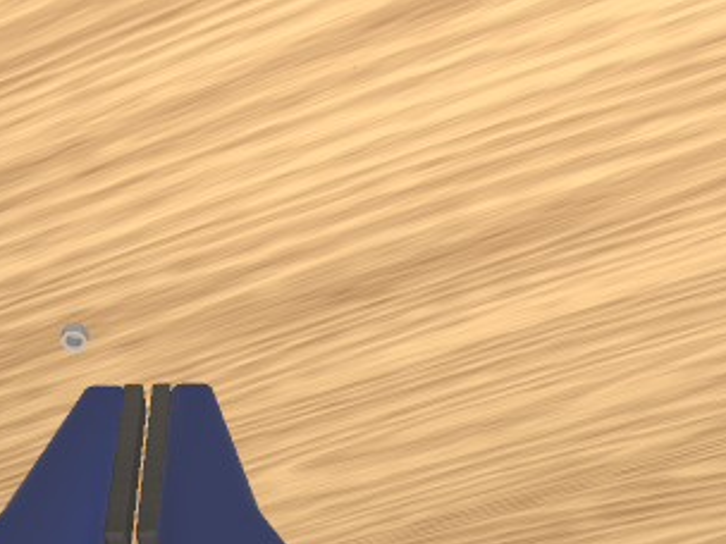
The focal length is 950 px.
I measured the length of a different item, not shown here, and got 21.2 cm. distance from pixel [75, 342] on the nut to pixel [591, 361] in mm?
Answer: 212 millimetres.
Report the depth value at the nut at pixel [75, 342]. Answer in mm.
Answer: 367 millimetres.
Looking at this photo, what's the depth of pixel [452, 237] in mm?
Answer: 359 millimetres.
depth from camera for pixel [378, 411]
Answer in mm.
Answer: 412 millimetres.
